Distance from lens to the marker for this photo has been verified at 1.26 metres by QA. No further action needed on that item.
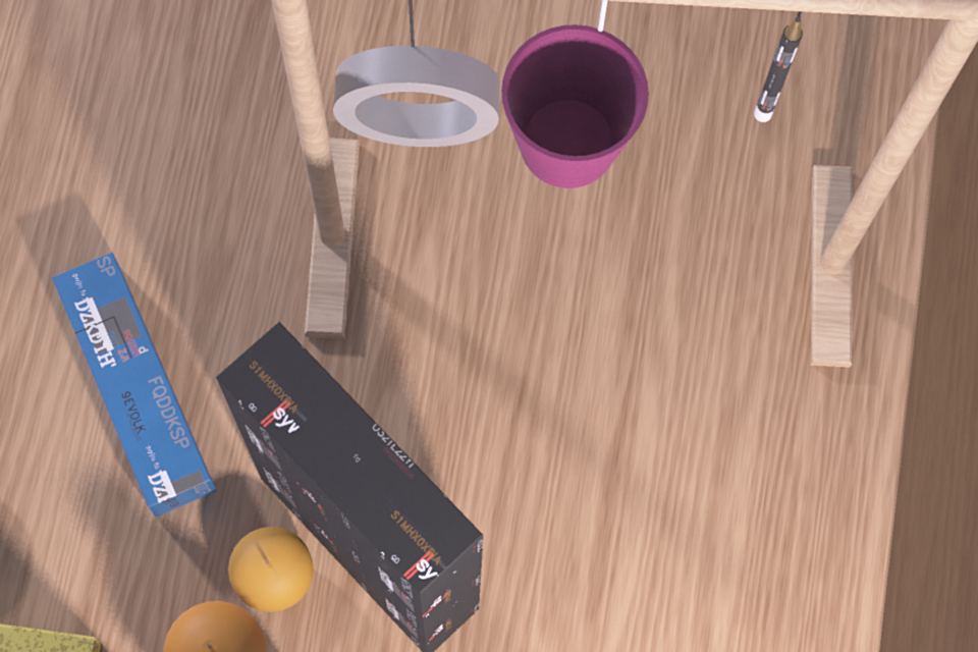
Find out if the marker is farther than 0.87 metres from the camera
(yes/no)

yes

